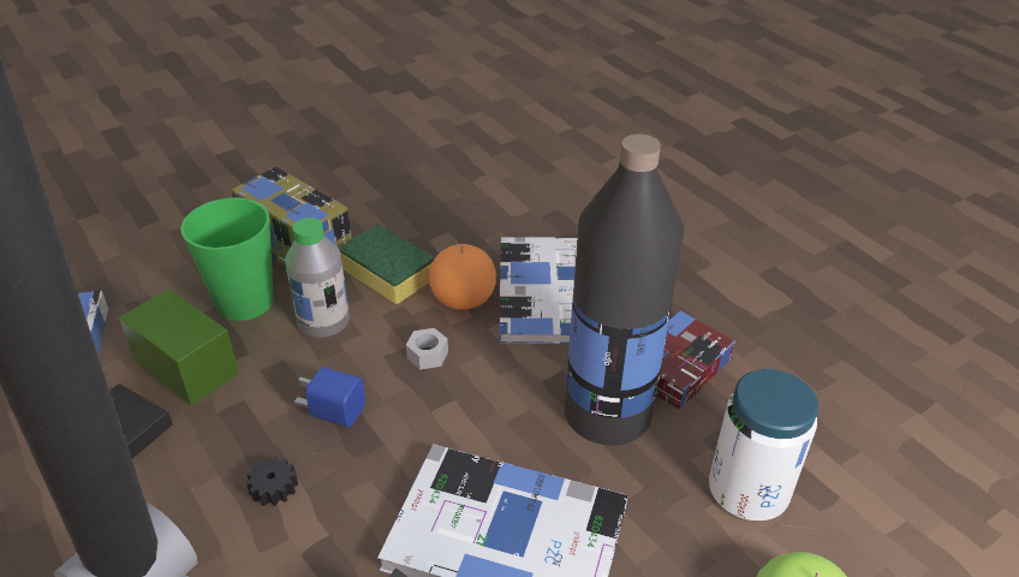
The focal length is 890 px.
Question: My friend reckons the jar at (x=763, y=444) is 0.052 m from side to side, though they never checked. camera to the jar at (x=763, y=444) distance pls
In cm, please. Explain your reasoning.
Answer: Actual span: about 6.9 cm
Edge pixels: (722, 431), (804, 458)
Apparent span = sqrt((804 - 722)^2 + (458 - 431)^2) = 86 px
Depth = focal length * actual span / apparent span = 890 * 6.9 / 86 = 71.4 cm
